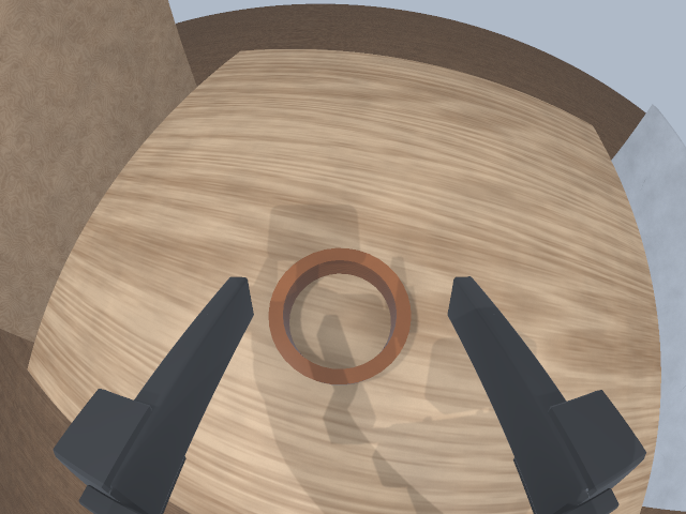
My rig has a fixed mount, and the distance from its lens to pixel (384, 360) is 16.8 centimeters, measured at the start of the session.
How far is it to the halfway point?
8.4 centimeters
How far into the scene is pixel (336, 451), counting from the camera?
16.1 centimeters
